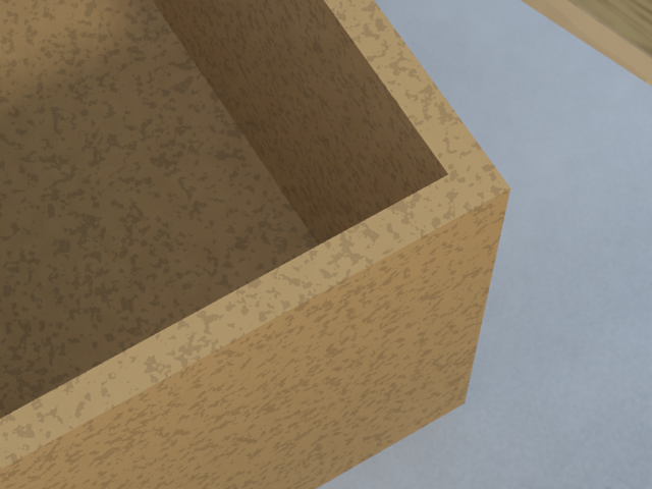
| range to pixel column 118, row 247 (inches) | 23 |
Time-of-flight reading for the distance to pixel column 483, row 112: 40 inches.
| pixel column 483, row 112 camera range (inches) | 40 |
